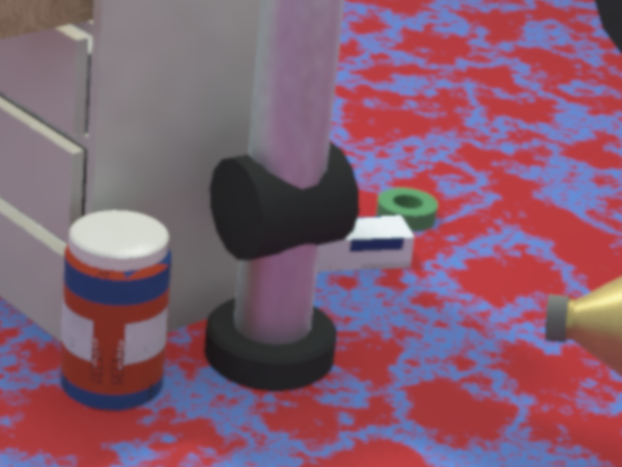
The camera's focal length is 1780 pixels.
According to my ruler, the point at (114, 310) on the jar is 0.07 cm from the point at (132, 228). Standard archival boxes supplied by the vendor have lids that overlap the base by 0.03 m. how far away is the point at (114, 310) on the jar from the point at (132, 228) 0.07 cm can't be right. It looks like about 0.07 m.
